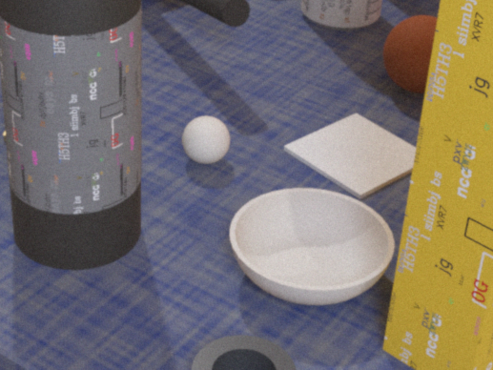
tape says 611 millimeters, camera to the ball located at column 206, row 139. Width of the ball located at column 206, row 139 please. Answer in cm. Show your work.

Distance from the camera = 61.1 cm (from the question)
Edge pixels: (182, 140), (229, 140)
Apparent size = 229 − 182 = 47 px
Focal length ≈ 1080 px
Actual size = distance from the camera × apparent size / focal length = 61.1 × 47 / 1080 = 2.7 cm
